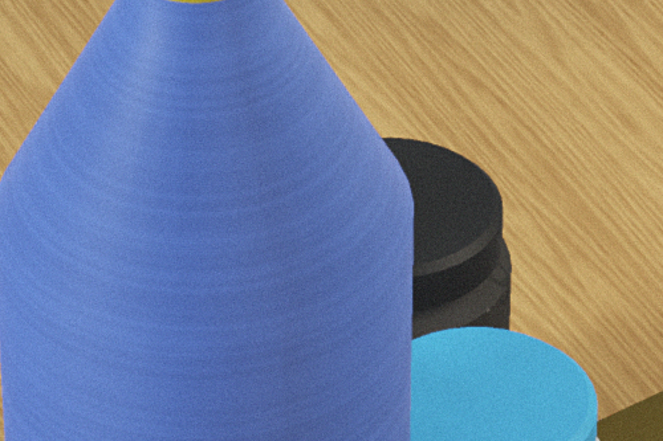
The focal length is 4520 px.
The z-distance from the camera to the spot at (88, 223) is 91.1 cm.
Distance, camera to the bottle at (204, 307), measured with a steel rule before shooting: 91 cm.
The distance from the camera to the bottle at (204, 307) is 91 cm.
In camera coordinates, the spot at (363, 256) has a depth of 92.4 cm.
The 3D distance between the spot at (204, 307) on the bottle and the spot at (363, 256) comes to 3.6 cm.
